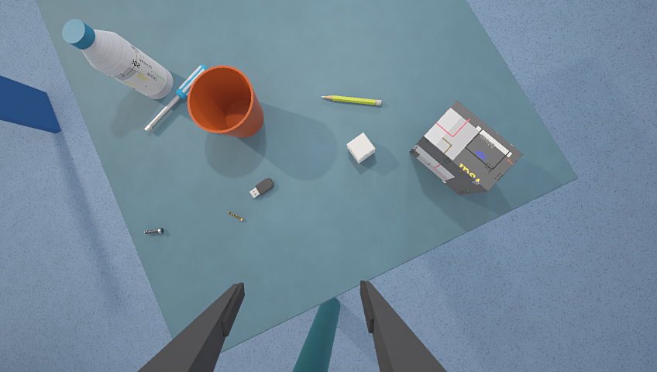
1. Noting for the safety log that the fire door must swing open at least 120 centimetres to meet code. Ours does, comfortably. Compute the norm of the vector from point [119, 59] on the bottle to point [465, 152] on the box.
44.8 centimetres.
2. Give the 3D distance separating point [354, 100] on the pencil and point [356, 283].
27 centimetres.
